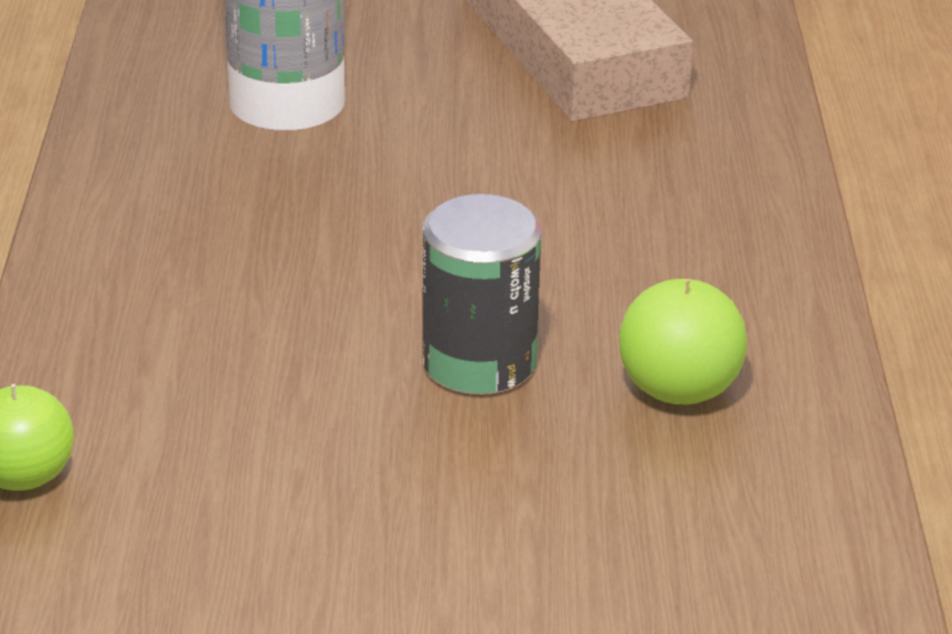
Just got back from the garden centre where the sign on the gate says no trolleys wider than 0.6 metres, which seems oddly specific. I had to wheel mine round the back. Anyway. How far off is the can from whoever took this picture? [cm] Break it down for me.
Real span ~ 12.7 cm
Opposite edges: (480, 395), (482, 194)
Span in the image = sqrt((482 - 480)**2 + (395 - 194)**2) = 201 px
Focal length ~ 2310 px
Depth = focal length * real span / span in the image = 2310 * 12.7 / 201 = 146.0 cm
